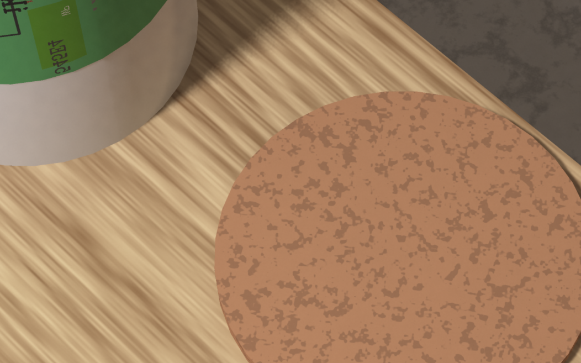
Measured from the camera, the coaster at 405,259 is 454 mm away.
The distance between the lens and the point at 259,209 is 462 mm.
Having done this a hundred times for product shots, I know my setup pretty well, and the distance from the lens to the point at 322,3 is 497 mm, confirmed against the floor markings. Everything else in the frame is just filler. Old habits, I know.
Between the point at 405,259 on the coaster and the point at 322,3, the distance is 83 mm.
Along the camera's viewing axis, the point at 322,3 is 497 mm out.
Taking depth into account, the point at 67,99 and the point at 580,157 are 1137 mm apart.
